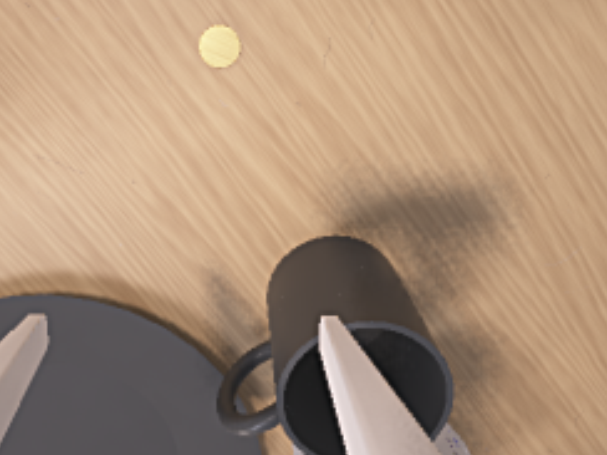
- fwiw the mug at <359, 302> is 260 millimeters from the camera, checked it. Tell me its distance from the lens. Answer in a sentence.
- The mug at <359, 302> has a depth from the camera of 260 millimeters.
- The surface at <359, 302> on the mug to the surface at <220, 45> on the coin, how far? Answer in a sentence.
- In the real scene, the surface at <359, 302> on the mug and the surface at <220, 45> on the coin are separated by 131 millimeters, point to point.
